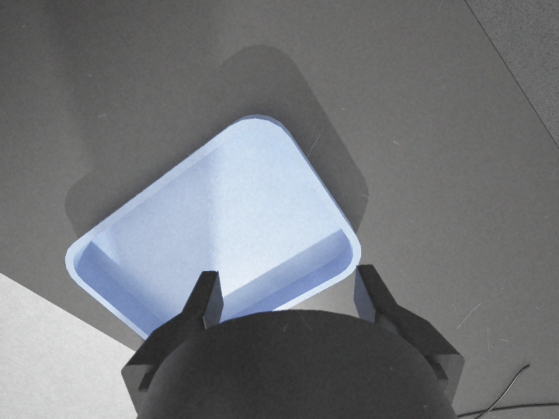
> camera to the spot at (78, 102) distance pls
262 mm
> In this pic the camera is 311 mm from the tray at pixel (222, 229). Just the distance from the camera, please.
311 mm
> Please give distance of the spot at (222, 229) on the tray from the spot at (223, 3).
200 mm
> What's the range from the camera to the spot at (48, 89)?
258 mm
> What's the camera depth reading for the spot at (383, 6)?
234 mm
